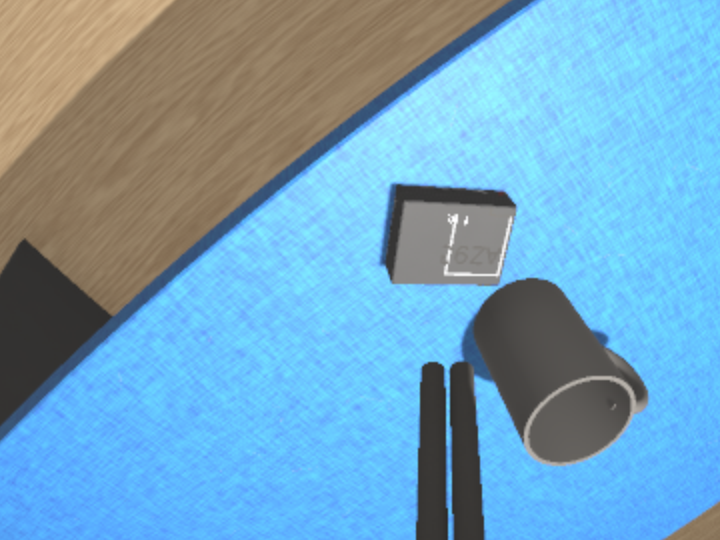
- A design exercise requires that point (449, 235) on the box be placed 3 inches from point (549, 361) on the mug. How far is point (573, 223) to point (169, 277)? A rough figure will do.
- ~11 inches
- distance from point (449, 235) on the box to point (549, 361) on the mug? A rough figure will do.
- ~4 inches
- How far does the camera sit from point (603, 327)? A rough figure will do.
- ~19 inches
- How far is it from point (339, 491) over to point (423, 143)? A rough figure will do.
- ~12 inches
